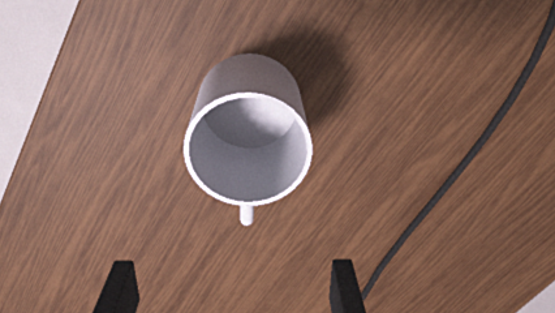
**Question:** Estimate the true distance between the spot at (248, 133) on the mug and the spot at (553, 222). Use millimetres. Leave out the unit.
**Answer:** 298

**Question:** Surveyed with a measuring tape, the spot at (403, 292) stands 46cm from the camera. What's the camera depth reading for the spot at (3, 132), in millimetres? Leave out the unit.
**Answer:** 1037

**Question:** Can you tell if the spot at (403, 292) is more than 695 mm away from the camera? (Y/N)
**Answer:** N.

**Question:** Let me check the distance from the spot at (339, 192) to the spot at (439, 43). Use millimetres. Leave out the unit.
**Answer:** 146

